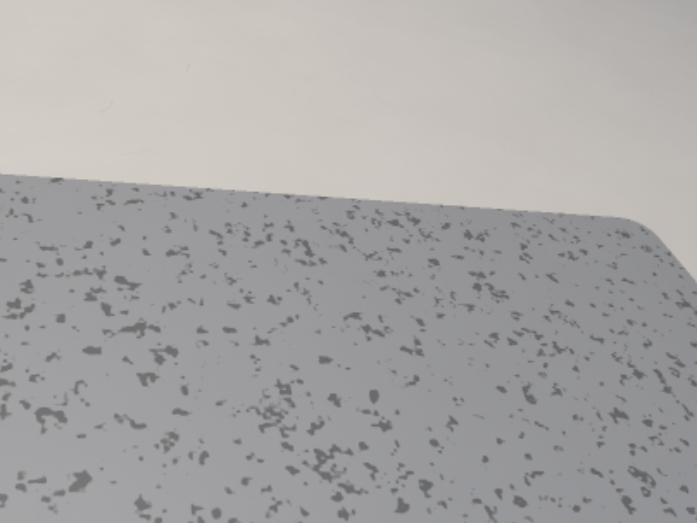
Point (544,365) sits 12 inches from the camera.
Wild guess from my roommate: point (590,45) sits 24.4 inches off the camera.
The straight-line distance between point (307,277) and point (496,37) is 12.9 inches.
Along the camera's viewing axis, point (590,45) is 24 inches out.
